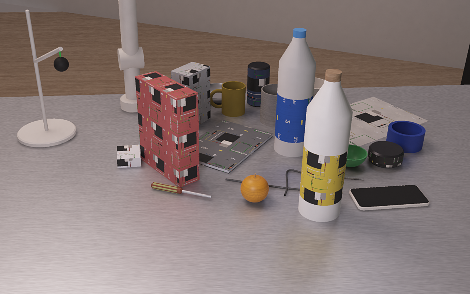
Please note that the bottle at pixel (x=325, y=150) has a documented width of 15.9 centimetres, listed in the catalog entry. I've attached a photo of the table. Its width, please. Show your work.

Real span = 15.9 cm, as given
There's nothing to calculate: the width is 15.9 cm.
